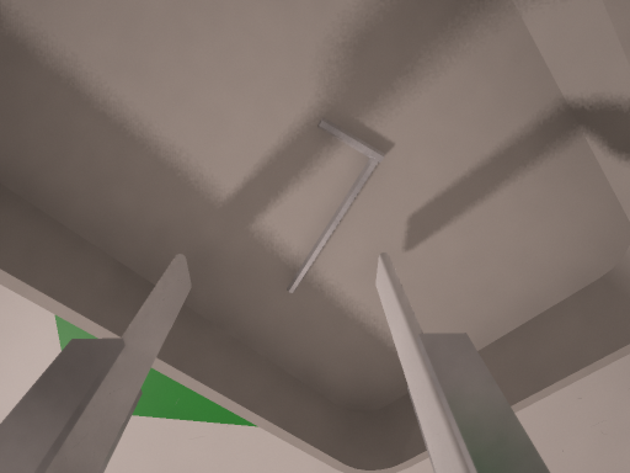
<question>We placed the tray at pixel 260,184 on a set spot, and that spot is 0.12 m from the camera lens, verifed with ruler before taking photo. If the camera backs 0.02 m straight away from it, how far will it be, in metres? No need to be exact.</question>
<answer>0.14 m</answer>
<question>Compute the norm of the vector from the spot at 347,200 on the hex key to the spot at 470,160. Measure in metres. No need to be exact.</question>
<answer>0.05 m</answer>
